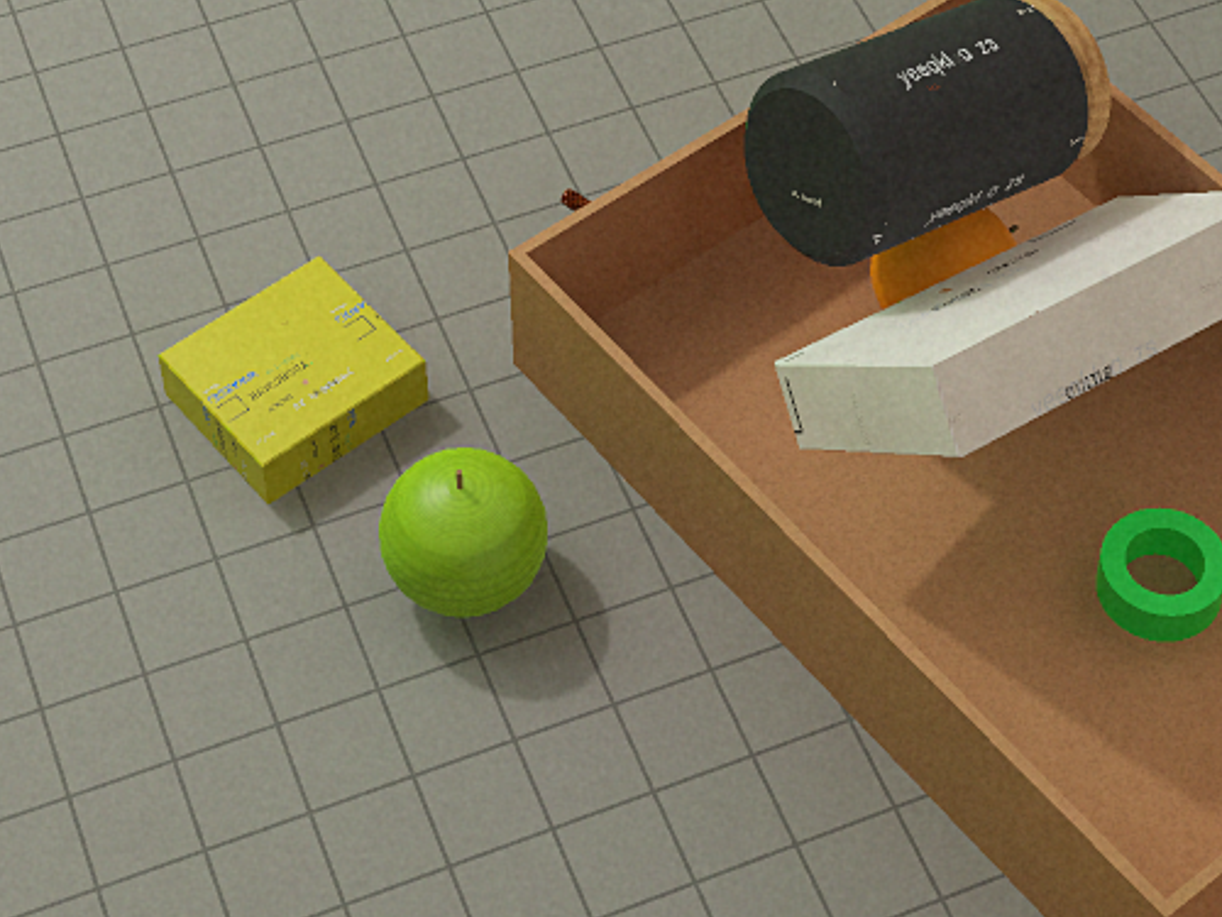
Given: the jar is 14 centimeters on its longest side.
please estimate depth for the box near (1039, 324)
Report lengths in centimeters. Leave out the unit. 102.3
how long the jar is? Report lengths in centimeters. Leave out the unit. 14
